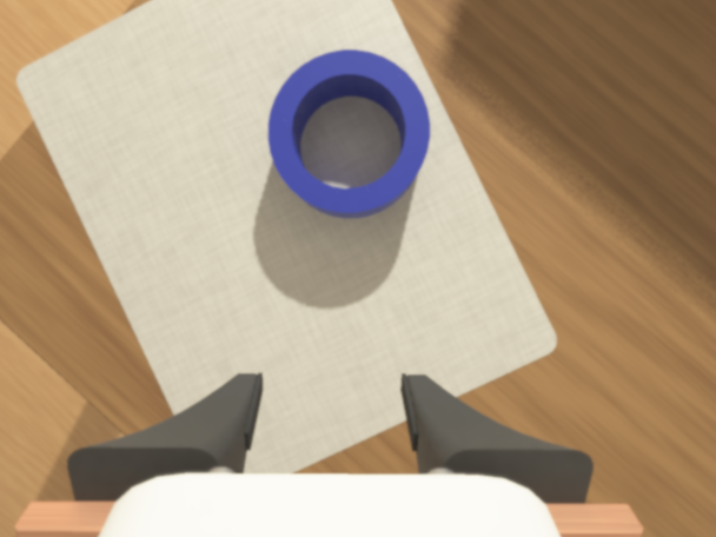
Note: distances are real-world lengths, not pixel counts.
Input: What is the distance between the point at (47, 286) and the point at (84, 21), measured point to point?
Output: ~43 in
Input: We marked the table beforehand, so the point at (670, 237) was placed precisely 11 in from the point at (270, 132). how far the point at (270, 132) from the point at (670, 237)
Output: 11 in
